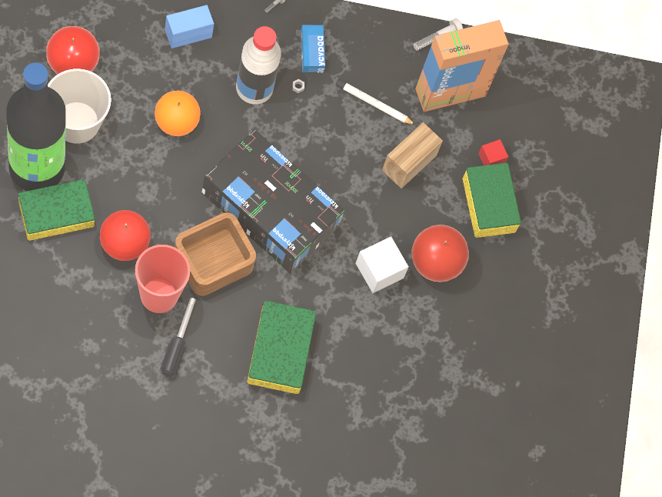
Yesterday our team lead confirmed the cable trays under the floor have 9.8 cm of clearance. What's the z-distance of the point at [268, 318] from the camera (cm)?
295 cm
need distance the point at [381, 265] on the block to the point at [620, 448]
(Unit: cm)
40 cm
